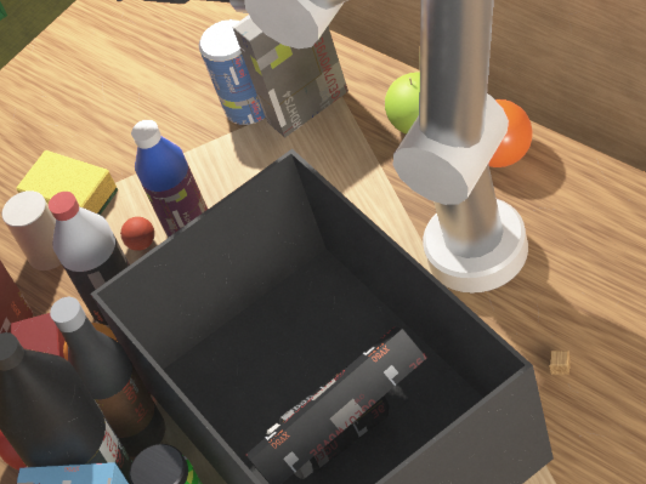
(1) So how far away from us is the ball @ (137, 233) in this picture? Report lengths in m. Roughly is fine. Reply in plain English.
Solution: Looks like 1.8 m.
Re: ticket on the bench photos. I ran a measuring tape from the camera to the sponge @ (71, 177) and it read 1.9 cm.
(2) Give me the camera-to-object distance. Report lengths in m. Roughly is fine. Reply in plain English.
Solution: Roughly 1.9 m. The 1.9 cm figure must have the wrong number or unit.
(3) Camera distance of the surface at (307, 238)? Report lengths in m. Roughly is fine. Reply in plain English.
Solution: Maybe 1.8 m.
